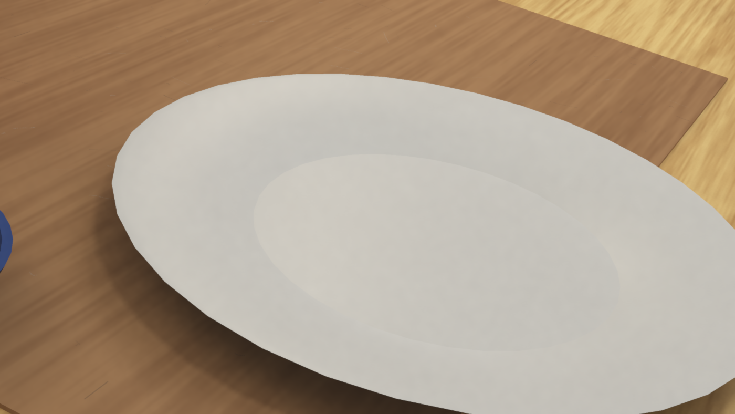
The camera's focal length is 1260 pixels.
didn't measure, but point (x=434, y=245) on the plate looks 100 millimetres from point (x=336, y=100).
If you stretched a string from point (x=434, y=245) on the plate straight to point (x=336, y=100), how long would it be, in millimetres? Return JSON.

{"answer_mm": 99}

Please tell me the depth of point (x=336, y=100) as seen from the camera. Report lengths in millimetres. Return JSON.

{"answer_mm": 512}

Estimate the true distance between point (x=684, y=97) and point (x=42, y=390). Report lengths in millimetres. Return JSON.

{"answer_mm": 396}

